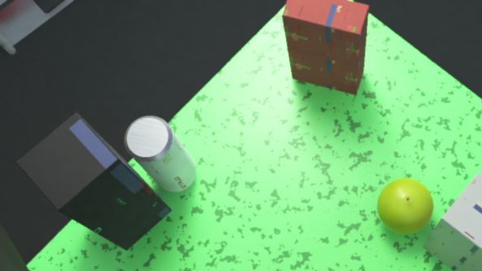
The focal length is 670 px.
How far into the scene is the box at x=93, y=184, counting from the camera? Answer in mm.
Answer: 640
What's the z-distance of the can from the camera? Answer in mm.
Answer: 723
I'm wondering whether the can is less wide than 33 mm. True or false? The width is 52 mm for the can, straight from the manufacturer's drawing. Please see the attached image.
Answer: False.
